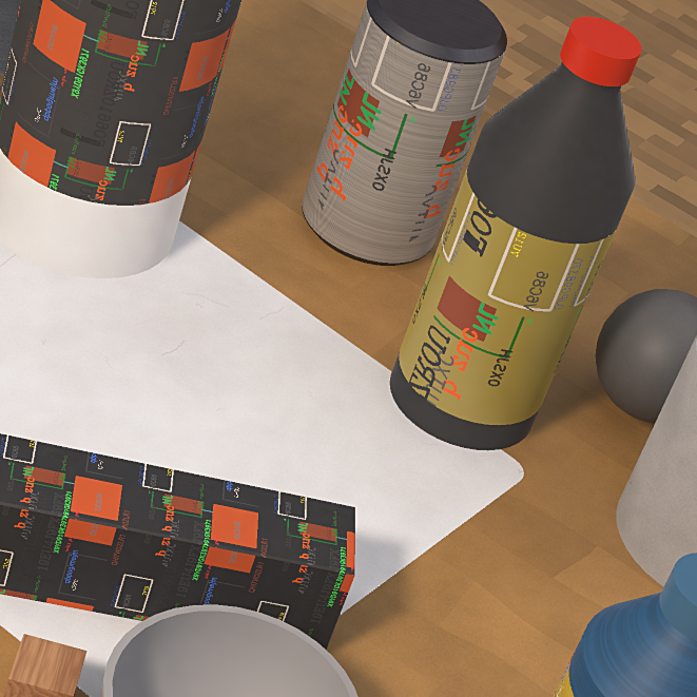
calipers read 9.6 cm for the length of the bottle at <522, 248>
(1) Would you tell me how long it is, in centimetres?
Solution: 9.6 cm
